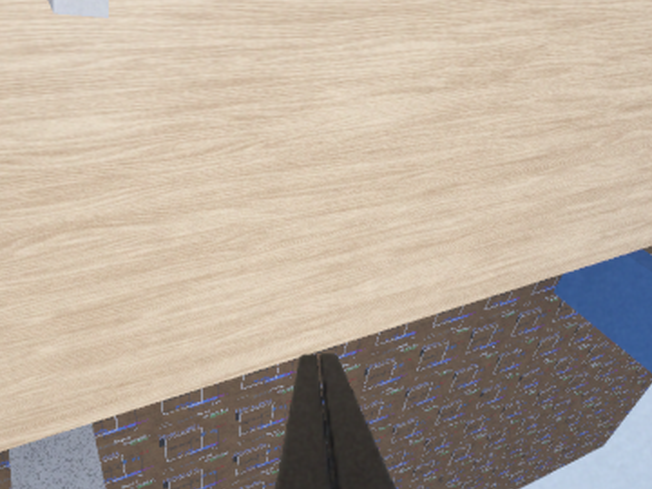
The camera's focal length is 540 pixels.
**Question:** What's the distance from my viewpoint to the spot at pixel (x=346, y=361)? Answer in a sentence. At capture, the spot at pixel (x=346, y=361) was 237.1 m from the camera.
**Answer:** Roughly 237.1 cm. The 237.1 m figure must have the wrong number or unit.

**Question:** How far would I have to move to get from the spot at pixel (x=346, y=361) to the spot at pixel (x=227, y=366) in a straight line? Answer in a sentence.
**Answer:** It's about 178.9 cm.

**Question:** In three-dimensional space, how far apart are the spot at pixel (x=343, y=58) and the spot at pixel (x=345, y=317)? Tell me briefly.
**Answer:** 34.2 cm

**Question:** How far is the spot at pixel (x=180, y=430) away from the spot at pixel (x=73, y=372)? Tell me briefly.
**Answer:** Around 170.4 cm.

